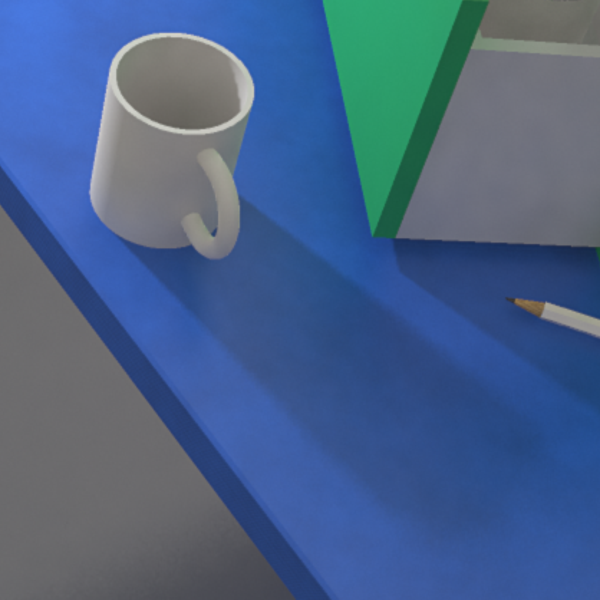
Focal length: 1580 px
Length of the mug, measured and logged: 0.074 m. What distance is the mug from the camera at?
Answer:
0.521 m
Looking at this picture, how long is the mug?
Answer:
0.074 m
